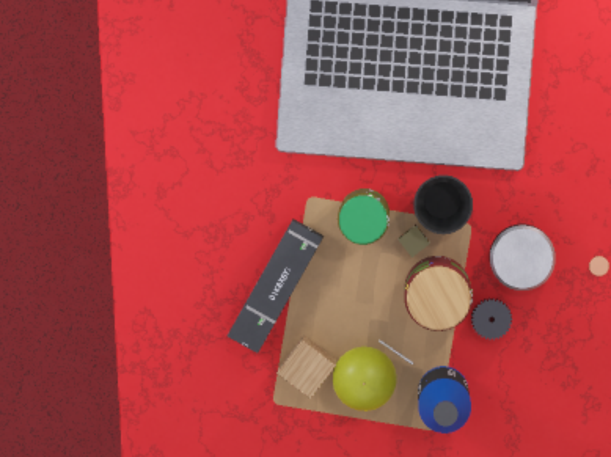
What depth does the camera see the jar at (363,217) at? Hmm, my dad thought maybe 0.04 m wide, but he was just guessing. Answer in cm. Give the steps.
Physical size ≈ 6.3 cm
Endpoints: (338, 216), (388, 216)
Apparent size = 388 - 338 = 50 px
Focal length ≈ 2440 px
Depth = focal length × physical size / apparent size = 2440 × 6.3 / 50 = 307.4 cm
